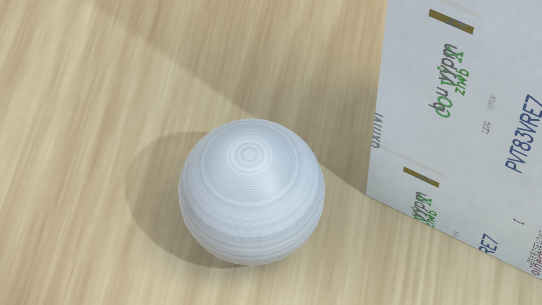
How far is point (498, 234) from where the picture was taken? 44.4 cm.
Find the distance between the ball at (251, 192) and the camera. 41.6 cm.
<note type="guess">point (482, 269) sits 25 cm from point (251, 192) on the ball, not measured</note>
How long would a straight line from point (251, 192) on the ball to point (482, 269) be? 10.5 cm.
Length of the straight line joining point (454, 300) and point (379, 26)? 13.7 cm.
